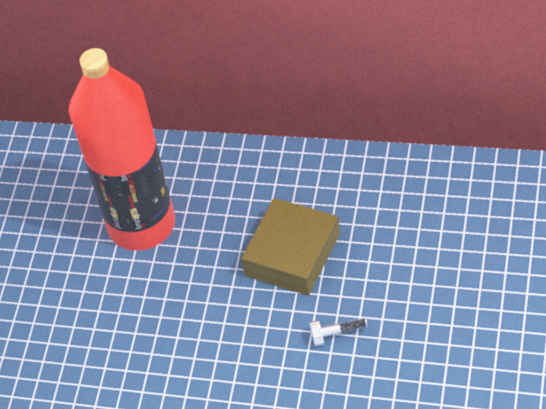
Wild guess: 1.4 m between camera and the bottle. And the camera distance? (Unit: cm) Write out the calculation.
Actual size ≈ 8.5 cm
Edge pixels: (84, 159), (154, 138)
Apparent size = √((154 − 84)² + (159 − 138)²) = 73 px
Focal length ≈ 1490 px
Distance = focal length × actual size ÷ apparent size = 1490 × 8.5 ÷ 73 = 173.5 cm
